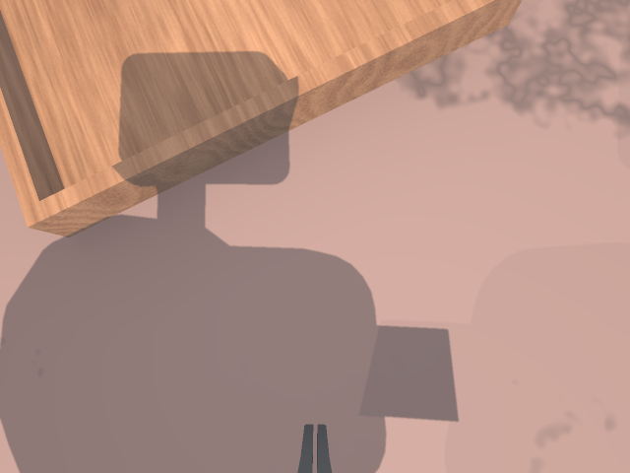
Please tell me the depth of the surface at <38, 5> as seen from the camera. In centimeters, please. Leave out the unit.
15

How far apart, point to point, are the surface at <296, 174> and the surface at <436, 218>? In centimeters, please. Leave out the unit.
4.6

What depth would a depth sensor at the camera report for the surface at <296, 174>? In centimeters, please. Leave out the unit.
13.4

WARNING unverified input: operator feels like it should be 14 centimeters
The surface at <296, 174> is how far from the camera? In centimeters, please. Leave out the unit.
13.4

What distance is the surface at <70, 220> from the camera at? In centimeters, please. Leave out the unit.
12.7

